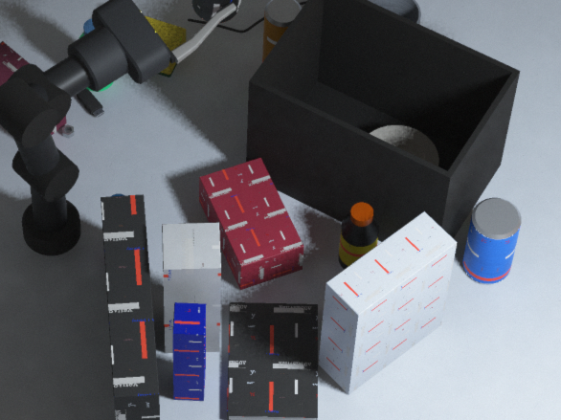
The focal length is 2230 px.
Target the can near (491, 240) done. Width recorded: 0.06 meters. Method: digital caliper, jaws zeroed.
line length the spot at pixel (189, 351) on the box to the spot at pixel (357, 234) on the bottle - 0.29 meters
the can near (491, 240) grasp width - 0.06 meters
